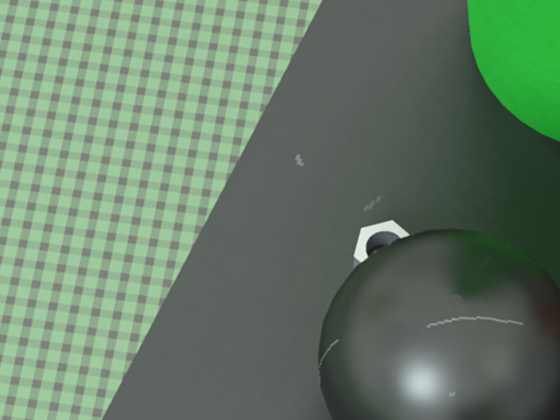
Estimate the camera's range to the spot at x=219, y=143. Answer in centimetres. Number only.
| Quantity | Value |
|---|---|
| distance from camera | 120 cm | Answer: 120
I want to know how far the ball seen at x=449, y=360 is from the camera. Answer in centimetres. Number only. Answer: 46.9
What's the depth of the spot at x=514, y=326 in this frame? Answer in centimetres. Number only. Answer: 47.2
